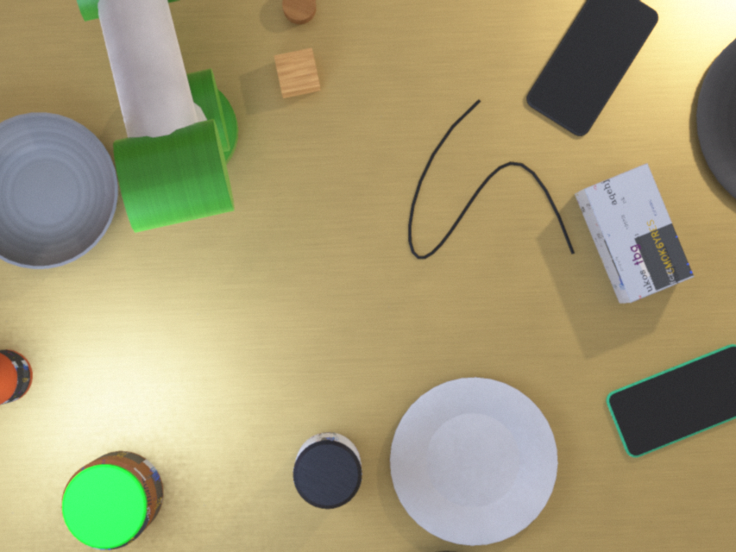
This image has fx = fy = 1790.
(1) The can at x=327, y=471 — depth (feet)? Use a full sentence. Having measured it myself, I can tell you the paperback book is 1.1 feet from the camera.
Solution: The can at x=327, y=471 has a depth from the camera of 5.6 feet.
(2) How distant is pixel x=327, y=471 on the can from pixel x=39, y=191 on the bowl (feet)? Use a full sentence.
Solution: From pixel x=39, y=191 on the bowl to pixel x=327, y=471 on the can it is 1.4 feet.
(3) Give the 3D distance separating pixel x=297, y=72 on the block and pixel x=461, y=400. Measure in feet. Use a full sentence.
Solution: The Euclidean distance from pixel x=297, y=72 on the block to pixel x=461, y=400 measures 1.2 feet.
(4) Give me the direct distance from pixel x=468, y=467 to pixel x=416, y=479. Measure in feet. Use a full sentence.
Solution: Pixel x=468, y=467 and pixel x=416, y=479 are 0.2 feet apart.
